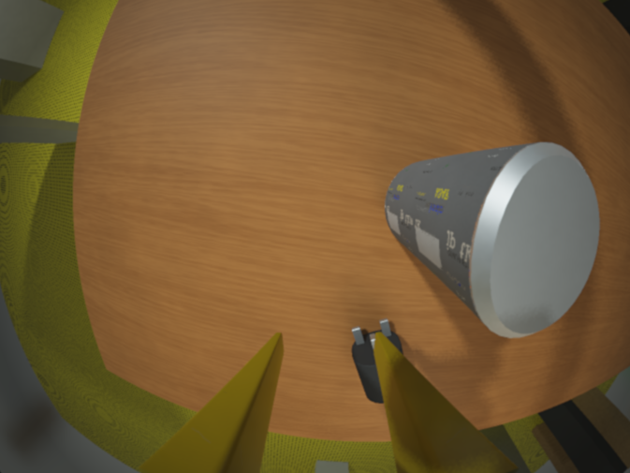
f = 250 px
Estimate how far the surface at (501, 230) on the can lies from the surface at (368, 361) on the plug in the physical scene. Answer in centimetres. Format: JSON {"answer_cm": 14.2}
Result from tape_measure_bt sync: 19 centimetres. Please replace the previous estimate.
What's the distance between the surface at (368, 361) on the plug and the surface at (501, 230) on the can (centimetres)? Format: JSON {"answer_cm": 19}
